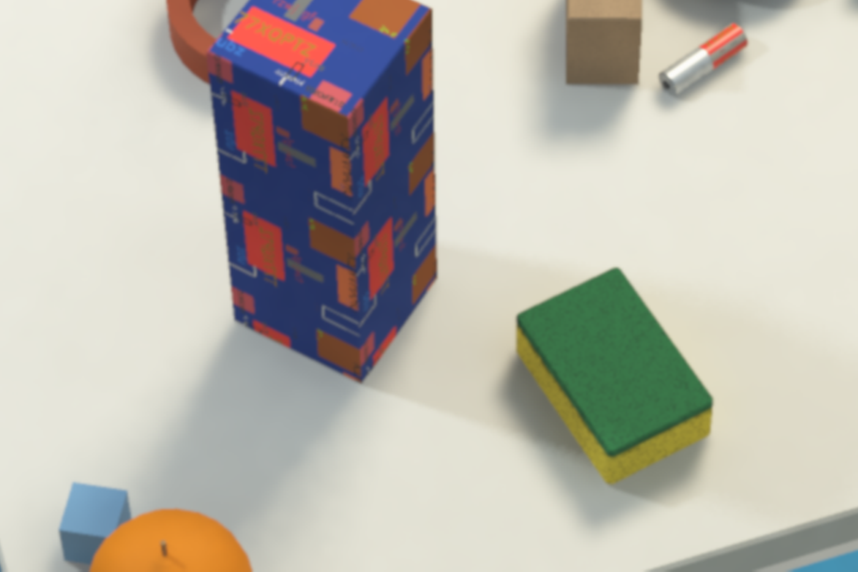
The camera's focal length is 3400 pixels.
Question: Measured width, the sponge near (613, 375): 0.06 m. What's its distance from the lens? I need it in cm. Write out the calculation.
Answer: True size = 6.0 cm (given)
Edge pixels: (558, 411), (668, 336)
Size in the image = √((668 − 558)² + (411 − 336)²) = 133 px
Distance from the camera = focal length × true size ÷ size in the image = 3400 × 6.0 ÷ 133 = 153.4 cm
